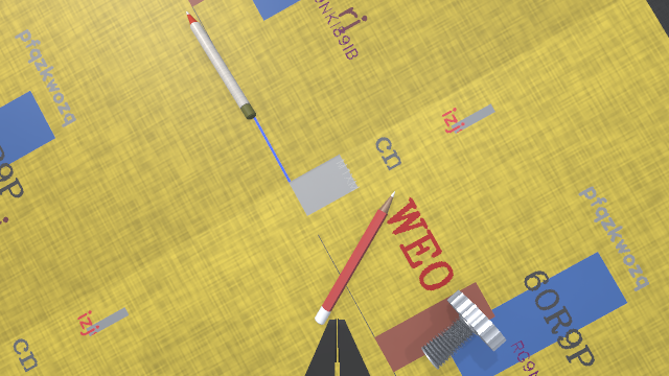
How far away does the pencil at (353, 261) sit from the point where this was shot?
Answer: Roughly 250 mm.
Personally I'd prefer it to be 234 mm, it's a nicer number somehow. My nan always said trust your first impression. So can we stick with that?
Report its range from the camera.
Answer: Roughly 250 mm.
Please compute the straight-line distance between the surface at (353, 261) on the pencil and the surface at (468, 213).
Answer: Roughly 116 mm.
